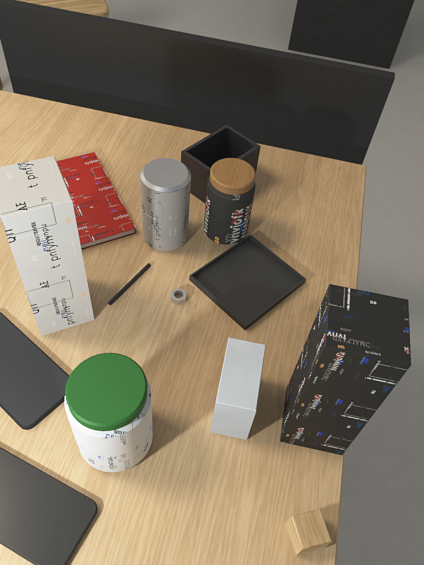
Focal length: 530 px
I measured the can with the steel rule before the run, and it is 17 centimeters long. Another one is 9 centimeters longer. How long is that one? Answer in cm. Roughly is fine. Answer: 26 centimeters.
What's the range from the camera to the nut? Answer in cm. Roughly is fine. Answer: Around 91 centimeters.
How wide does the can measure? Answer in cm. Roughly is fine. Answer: Around 8 centimeters.
